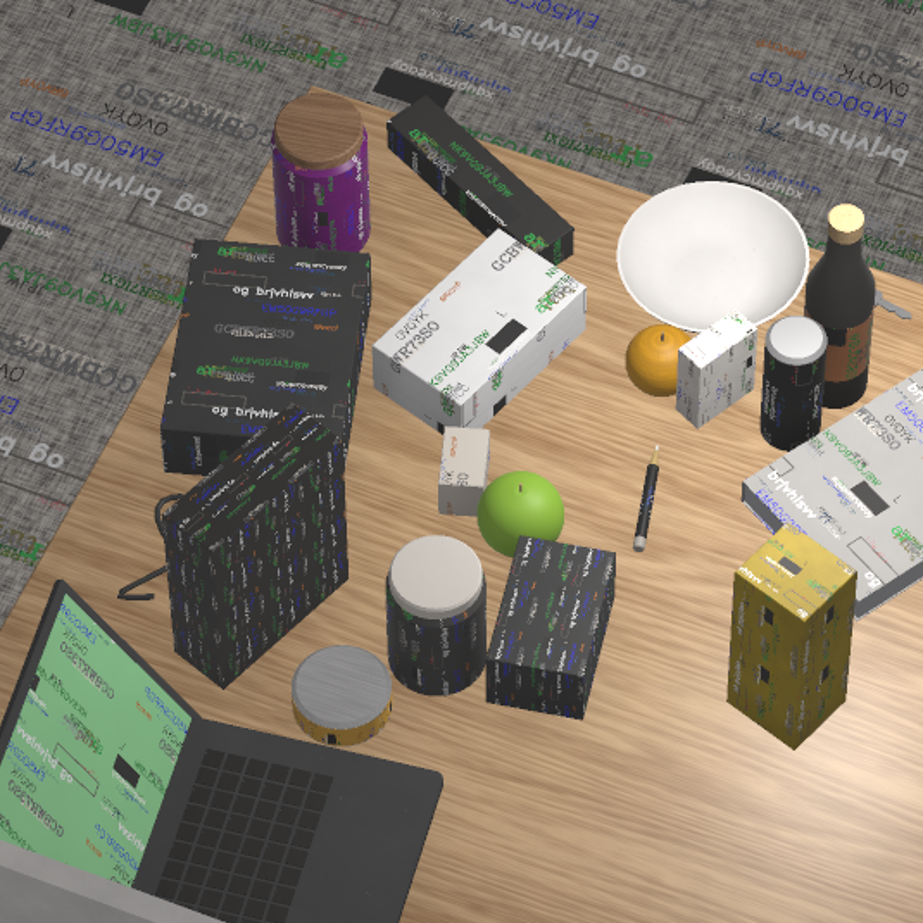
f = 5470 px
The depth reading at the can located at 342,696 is 460 cm.
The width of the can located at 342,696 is 8 cm.
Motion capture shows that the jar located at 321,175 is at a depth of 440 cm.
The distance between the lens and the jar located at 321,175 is 440 cm.
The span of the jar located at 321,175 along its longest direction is 13 cm.
